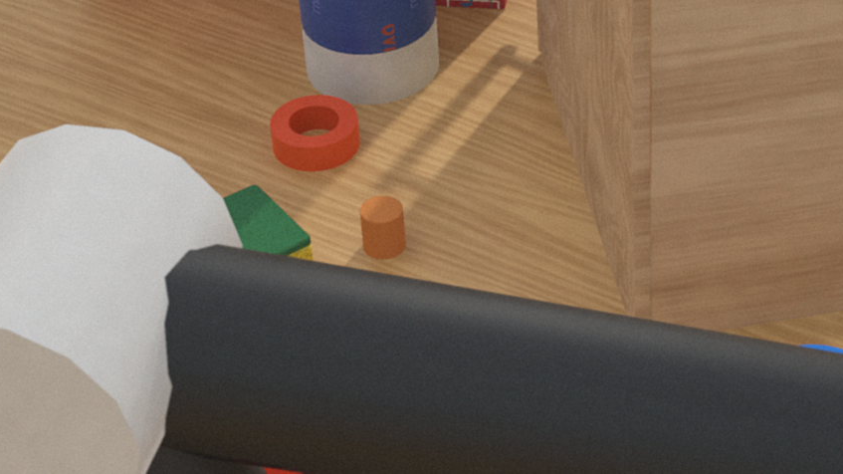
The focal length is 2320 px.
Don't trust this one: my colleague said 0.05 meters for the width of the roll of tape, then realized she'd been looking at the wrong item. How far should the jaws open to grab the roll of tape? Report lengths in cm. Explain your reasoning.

Distance ~ 145.9 cm
Endpoints: (272, 137), (358, 128)
Apparent size = sqrt((358 - 272)**2 + (137 - 128)**2) = 86 px
Real size = distance * apparent size / focal length = 145.9 * 86 / 2320 = 5.4 cm
